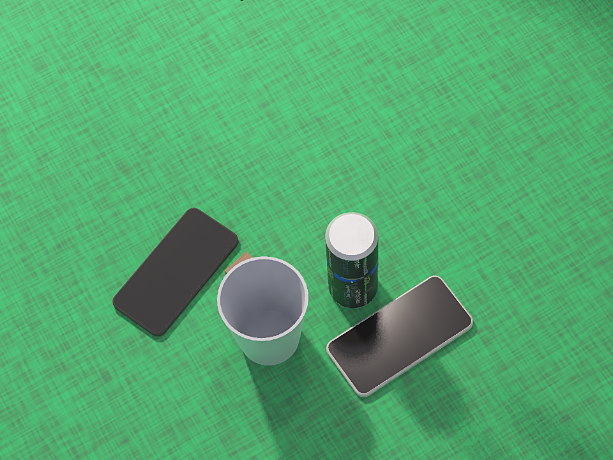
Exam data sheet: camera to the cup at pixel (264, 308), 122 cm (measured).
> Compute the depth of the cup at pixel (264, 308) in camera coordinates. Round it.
122 cm.
